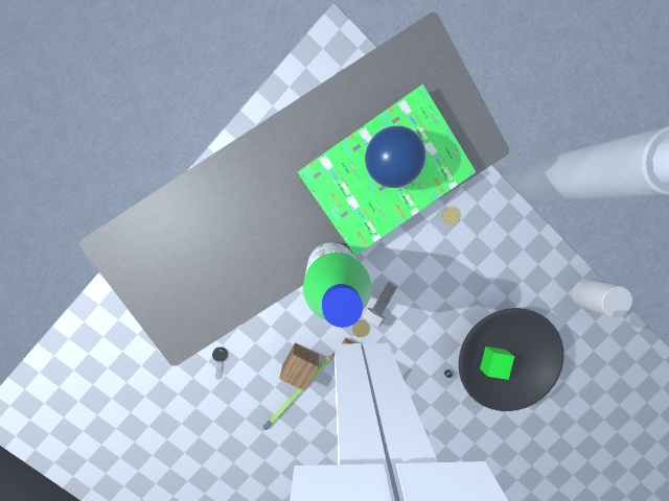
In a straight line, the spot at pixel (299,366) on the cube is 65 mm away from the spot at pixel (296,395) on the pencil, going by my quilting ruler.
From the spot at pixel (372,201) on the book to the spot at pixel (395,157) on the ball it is 80 mm.
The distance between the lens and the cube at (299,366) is 398 mm.
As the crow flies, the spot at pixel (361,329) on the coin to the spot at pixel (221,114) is 996 mm.
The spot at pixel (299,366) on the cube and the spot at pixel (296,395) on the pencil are 65 mm apart.
